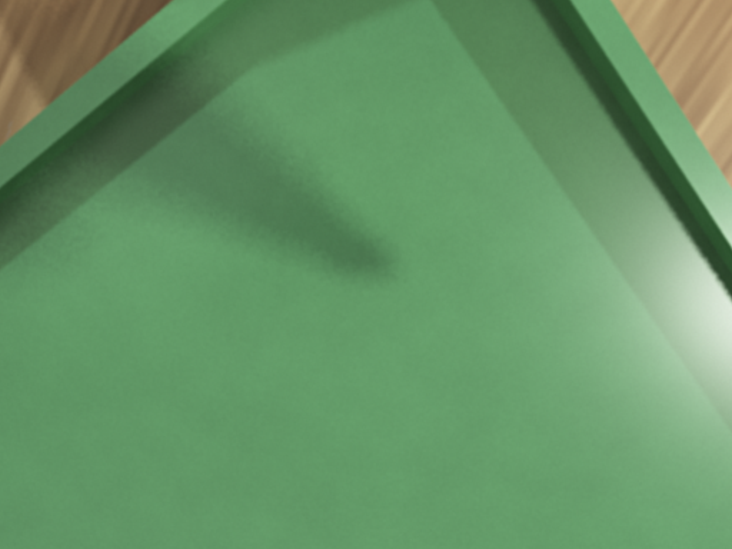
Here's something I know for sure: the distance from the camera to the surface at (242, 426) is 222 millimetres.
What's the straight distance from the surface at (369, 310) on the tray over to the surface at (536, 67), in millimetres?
74
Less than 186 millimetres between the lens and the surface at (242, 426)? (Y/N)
N
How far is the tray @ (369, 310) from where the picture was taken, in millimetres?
211
